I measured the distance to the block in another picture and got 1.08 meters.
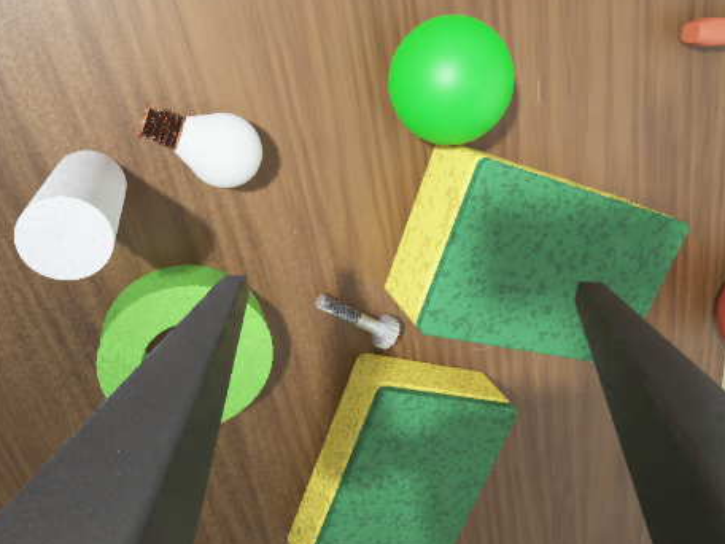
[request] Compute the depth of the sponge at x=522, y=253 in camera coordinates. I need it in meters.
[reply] about 0.208 meters
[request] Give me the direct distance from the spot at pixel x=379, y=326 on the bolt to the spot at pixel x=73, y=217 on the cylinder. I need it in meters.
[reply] about 0.13 meters
